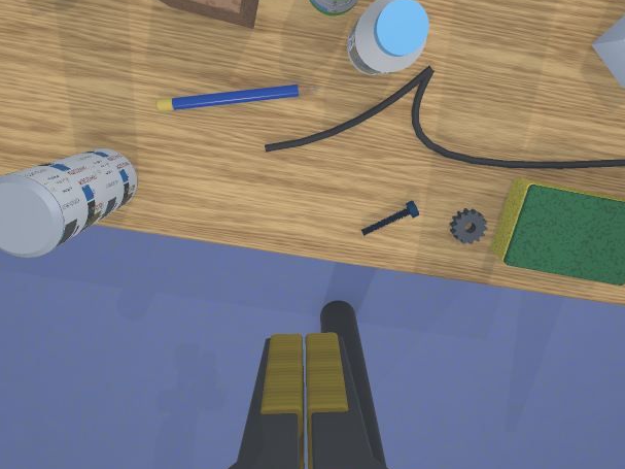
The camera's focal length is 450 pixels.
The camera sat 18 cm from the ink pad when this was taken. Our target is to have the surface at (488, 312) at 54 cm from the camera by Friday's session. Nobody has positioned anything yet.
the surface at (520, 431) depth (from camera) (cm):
126
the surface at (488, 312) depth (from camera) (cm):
114
